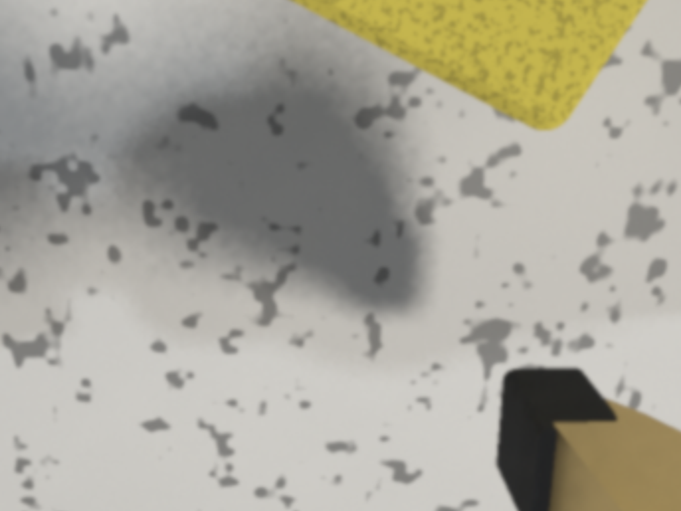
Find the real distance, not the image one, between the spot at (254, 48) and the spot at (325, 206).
2.8 centimetres
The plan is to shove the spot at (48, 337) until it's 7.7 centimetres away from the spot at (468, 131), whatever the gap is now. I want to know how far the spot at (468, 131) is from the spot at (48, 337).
8 centimetres
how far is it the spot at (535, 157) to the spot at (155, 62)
6.2 centimetres
